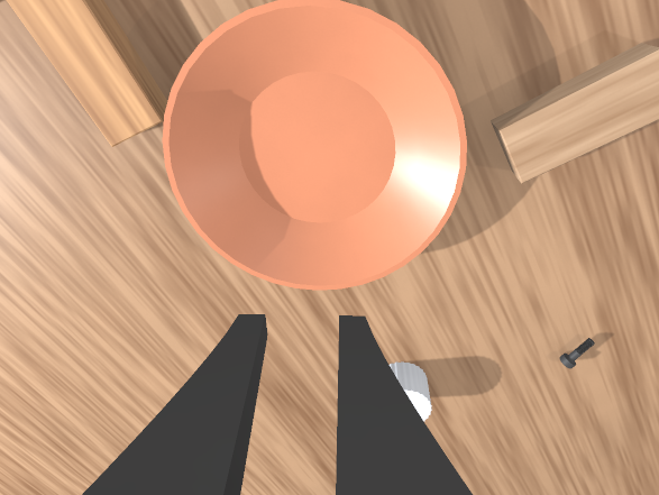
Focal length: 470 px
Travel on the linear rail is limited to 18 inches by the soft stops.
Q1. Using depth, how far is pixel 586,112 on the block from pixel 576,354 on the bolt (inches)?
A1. approx. 6.2 inches

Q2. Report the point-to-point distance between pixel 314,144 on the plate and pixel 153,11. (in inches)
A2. approx. 3.7 inches

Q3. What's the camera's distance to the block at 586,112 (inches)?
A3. approx. 8.2 inches

